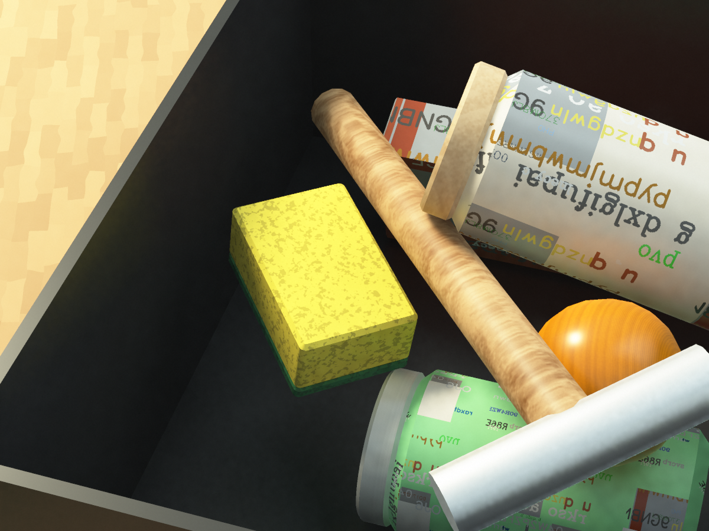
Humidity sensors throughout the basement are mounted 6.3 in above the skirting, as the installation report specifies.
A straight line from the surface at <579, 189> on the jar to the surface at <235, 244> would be 6.6 in long.
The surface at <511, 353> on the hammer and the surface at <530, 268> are 9.8 in apart.
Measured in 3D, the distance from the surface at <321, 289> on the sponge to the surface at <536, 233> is 3.9 in.
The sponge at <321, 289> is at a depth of 25.2 in.
